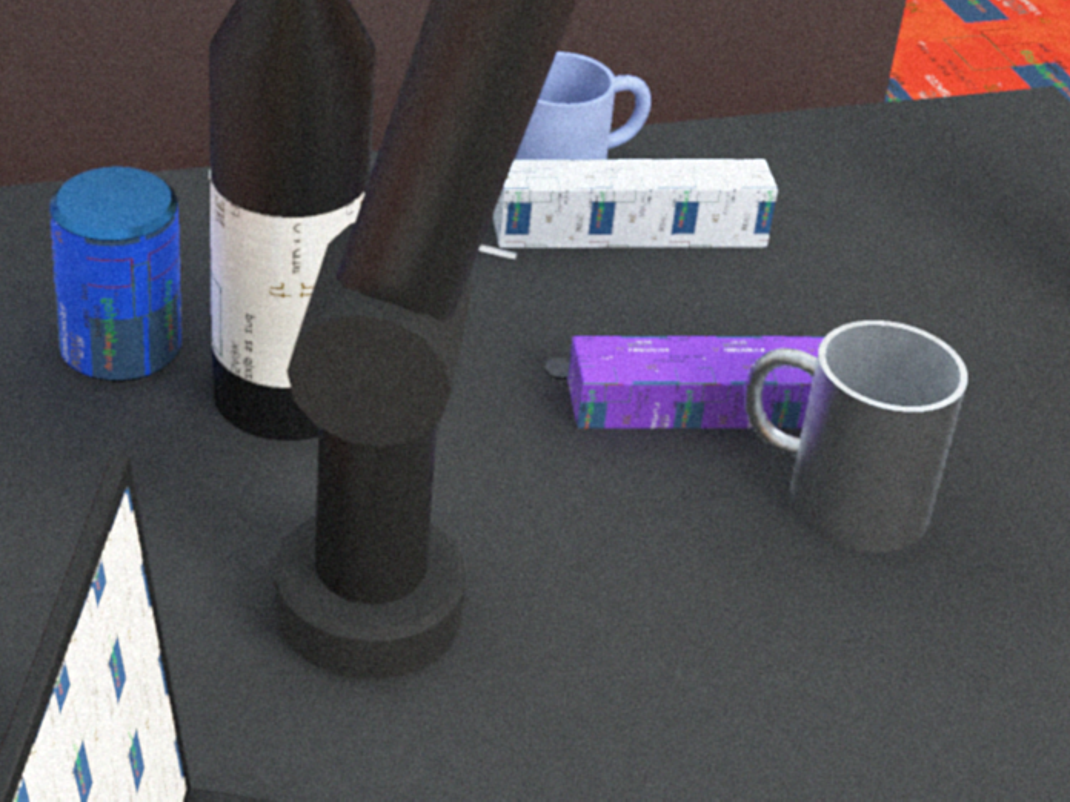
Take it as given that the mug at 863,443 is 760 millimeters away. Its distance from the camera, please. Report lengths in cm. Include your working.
Distance from the camera ≈ 76.0 cm (given)
There's nothing to calculate: the depth is 76.0 cm.
